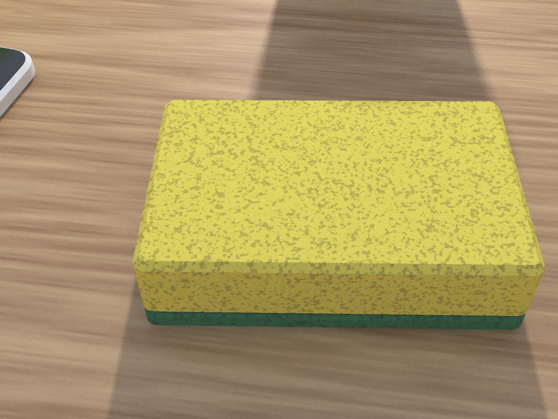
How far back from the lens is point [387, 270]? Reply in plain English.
It's about 18.6 centimeters away.
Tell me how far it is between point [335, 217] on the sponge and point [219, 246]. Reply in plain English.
The distance is about 3.3 centimeters.
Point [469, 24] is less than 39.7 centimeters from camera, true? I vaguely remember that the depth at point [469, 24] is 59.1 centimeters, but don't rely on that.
Yes.
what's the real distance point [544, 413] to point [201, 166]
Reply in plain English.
Just about 11.6 centimeters.
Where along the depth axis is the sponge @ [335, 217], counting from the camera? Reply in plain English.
I'd estimate 19.7 centimeters.
